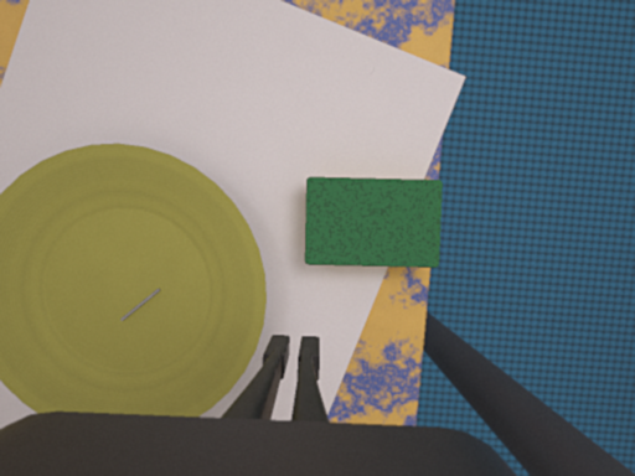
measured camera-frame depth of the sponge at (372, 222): 0.228m
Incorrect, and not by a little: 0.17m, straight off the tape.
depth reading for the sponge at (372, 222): 0.17m
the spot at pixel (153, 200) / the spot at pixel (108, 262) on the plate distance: 0.052m
